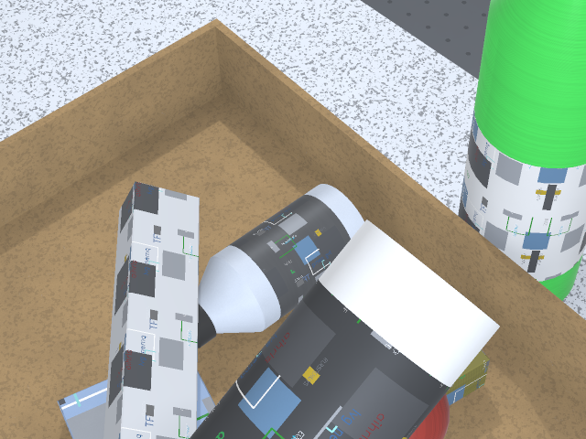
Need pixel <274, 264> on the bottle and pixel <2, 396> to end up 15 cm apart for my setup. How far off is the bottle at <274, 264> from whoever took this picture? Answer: ~72.3 cm
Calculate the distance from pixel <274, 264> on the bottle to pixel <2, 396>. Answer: ~20 cm
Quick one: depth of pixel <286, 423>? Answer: ~53.7 cm
